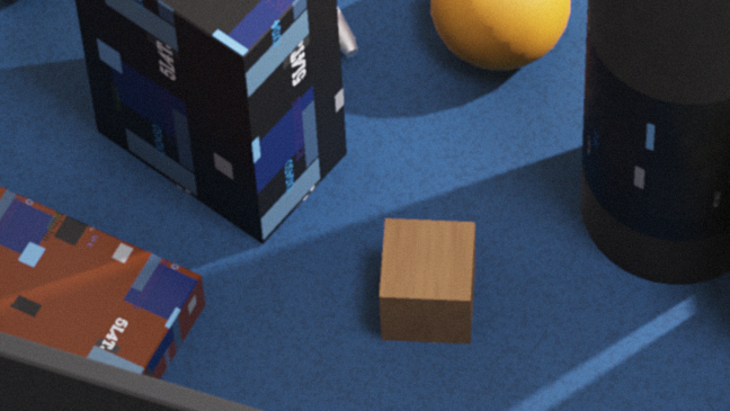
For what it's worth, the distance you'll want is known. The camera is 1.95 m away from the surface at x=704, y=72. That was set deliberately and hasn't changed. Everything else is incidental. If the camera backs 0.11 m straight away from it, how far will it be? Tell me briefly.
It works out to 2.06 m.
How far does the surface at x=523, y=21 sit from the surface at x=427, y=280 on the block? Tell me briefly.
Straight line: 0.17 m.
